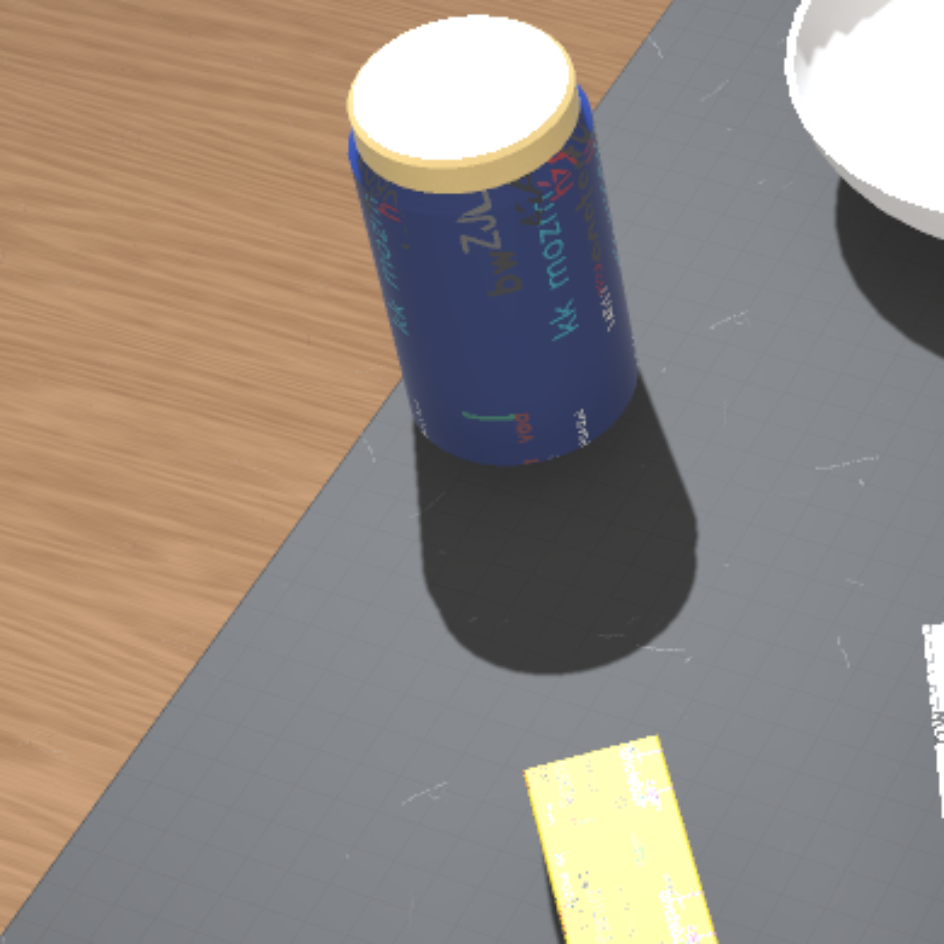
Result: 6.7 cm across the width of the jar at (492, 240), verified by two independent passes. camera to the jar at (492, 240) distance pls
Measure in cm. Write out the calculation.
True size = 6.7 cm (as stated)
Edges: (376, 268), (608, 212)
Apparent size = sqrt((608 - 376)**2 + (268 - 212)**2) = 239 px
Focal length ~ 3710 px
Distance from the camera = focal length * true size / apparent size = 3710 * 6.7 / 239 = 104.0 cm
